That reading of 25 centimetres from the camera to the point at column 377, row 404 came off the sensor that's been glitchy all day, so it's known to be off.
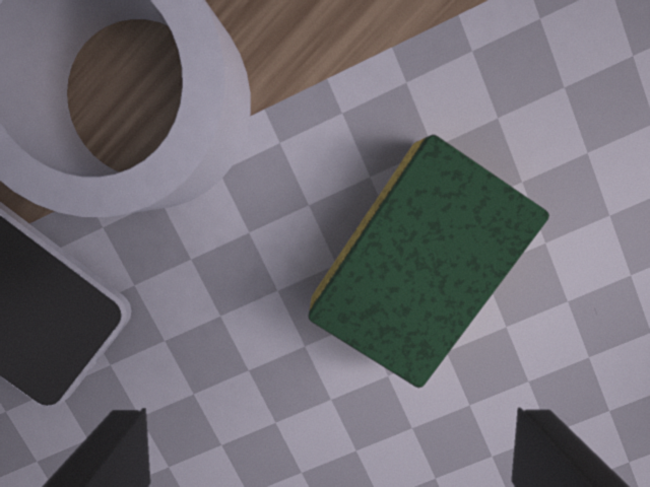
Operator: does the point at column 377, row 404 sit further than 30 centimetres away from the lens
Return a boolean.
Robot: false
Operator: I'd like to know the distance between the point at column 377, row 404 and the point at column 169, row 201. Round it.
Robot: They're about 15 centimetres apart.
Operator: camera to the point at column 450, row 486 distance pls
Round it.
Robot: I'd estimate 23 centimetres.
